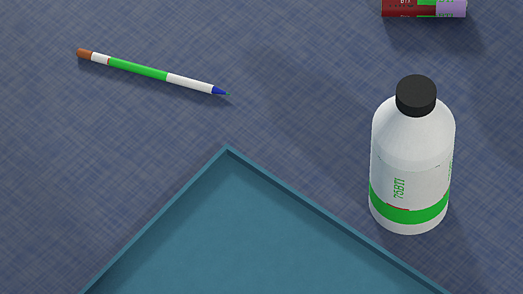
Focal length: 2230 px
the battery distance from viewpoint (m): 1.84
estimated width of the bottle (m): 0.06
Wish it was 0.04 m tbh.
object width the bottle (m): 0.06
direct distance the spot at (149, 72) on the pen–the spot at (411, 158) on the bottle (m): 0.27
